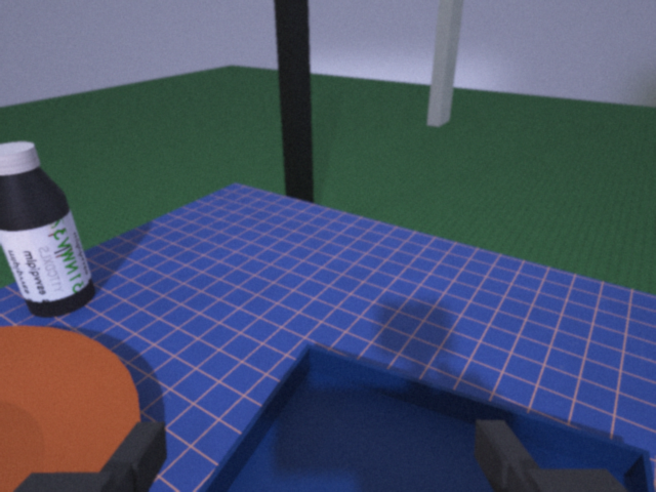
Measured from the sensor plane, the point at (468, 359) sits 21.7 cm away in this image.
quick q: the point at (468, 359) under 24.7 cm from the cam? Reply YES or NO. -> YES.
